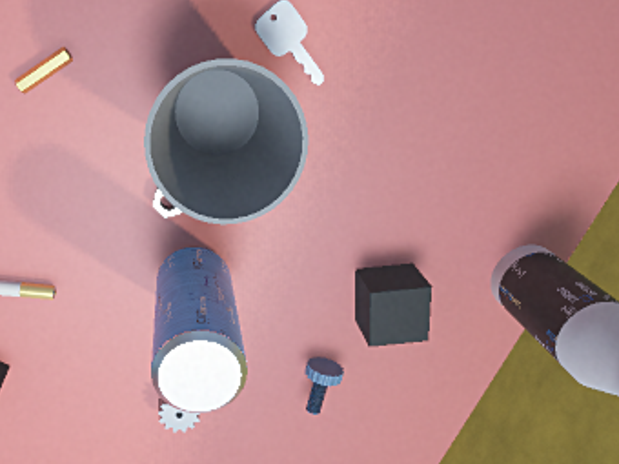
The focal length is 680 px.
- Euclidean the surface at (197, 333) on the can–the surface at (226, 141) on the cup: 14.9 cm
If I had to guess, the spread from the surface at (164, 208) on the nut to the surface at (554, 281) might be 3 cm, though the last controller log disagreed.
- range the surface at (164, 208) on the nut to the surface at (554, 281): 26.3 cm
